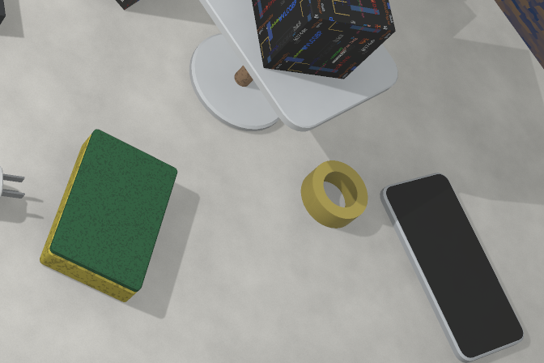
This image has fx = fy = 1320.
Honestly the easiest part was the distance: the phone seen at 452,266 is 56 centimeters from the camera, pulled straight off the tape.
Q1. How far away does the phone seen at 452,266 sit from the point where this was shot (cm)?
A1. 56 cm

